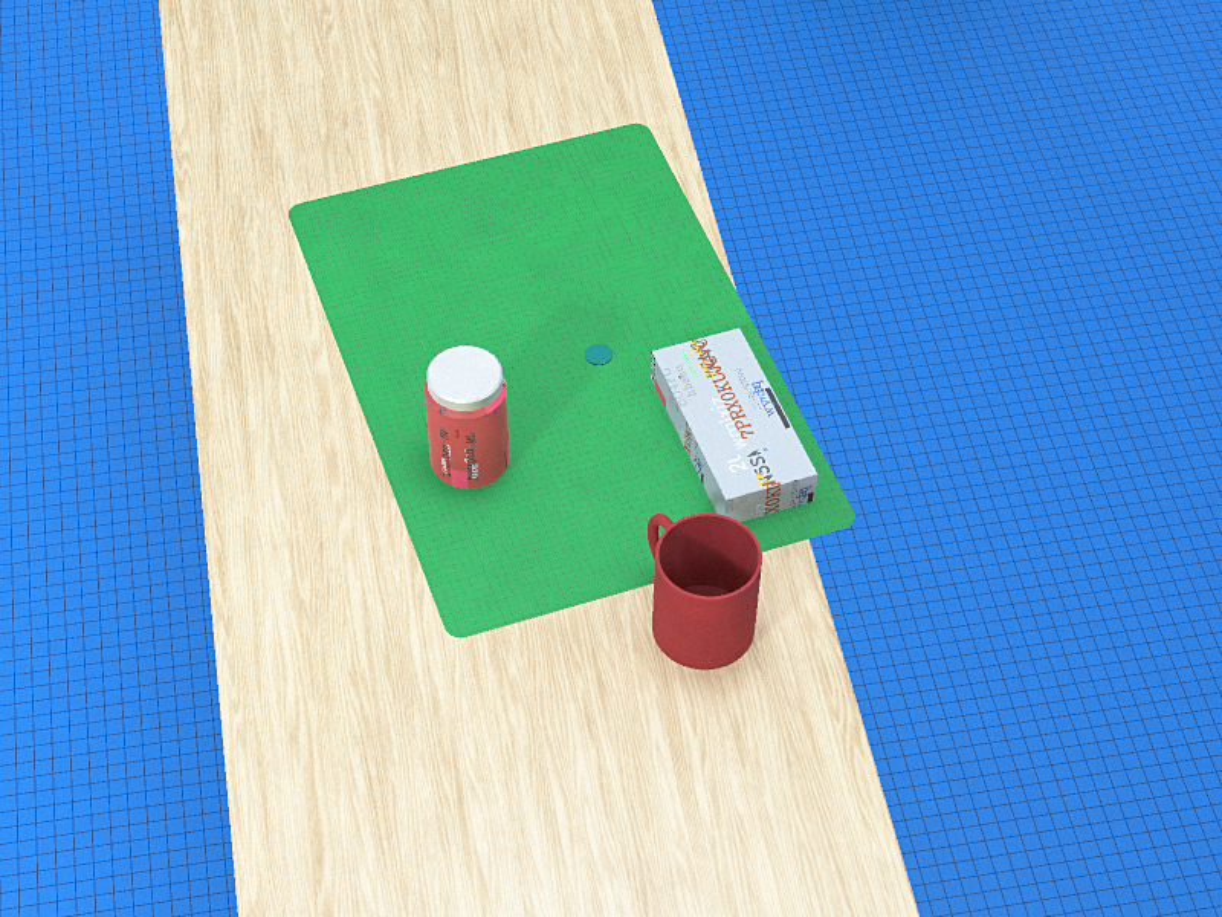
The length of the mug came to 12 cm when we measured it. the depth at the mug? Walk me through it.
Real size = 12.0 cm (given)
Edge pixels: (704, 514), (704, 668)
Size in the image = 668 − 514 = 154 px
Focal length ≈ 2290 px
Depth = focal length × real size / size in the image = 2290 × 12.0 / 154 = 178.4 cm
